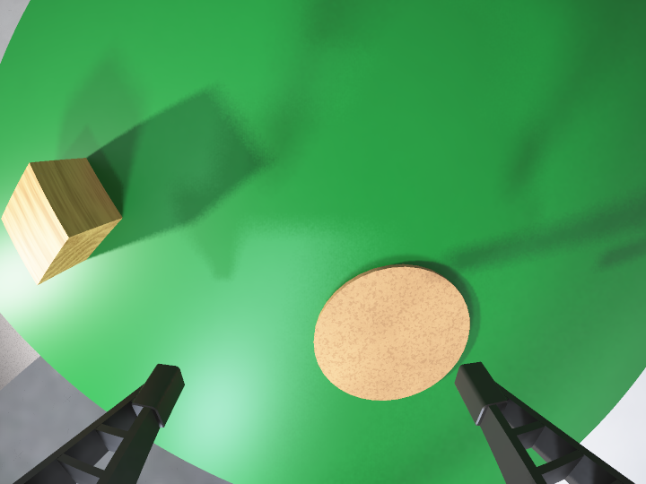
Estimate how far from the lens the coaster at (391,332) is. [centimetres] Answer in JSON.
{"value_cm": 15.5}
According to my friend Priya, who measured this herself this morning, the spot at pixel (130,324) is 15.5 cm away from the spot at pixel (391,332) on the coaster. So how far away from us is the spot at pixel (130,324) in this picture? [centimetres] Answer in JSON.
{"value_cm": 16.2}
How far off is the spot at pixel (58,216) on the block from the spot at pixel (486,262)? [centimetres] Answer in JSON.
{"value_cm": 20.9}
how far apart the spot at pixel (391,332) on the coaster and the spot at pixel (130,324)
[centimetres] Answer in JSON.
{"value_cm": 15.5}
